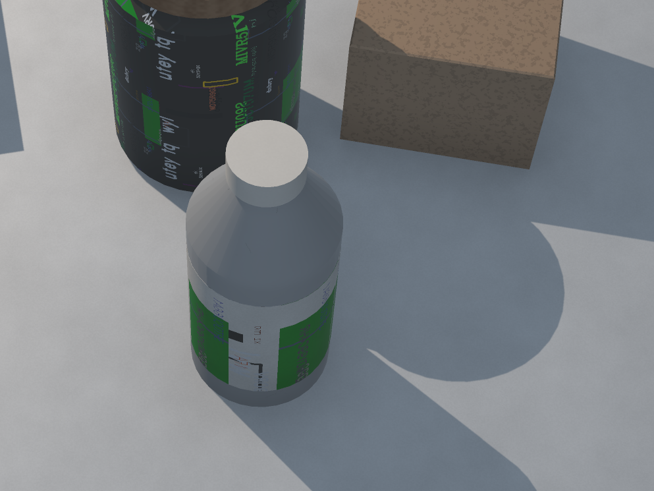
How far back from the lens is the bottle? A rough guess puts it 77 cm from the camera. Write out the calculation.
Actual size ≈ 5.9 cm
Edges: (187, 263), (338, 263)
Size in pixels = 338 - 187 = 151 px
Focal length ≈ 1560 px
Distance = focal length · actual size / size in pixels = 1560 · 5.9 / 151 = 61.0 cm
